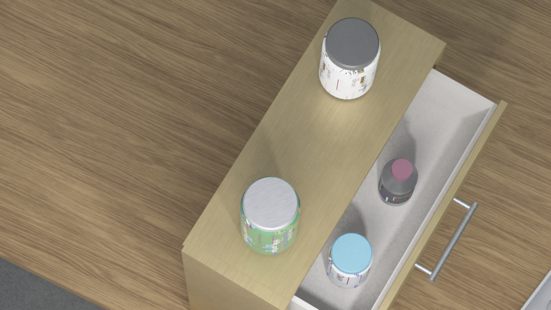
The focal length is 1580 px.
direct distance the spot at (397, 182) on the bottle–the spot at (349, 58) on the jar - 23 cm
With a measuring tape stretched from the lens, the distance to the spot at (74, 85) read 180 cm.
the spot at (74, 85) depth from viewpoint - 180 cm
